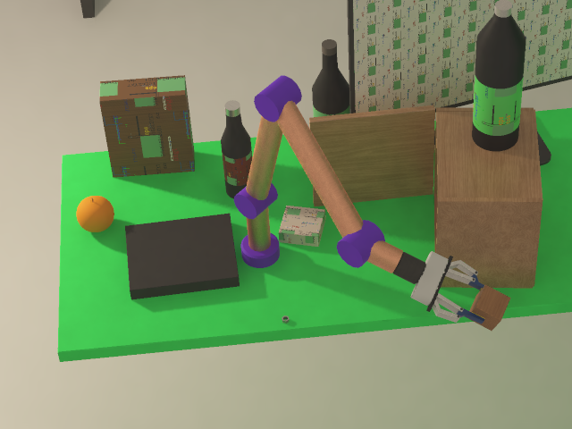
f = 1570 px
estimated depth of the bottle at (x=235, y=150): 3.11 metres
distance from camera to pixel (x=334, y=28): 4.74 metres
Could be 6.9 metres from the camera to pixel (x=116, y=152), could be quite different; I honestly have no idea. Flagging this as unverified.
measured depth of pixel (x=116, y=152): 3.22 metres
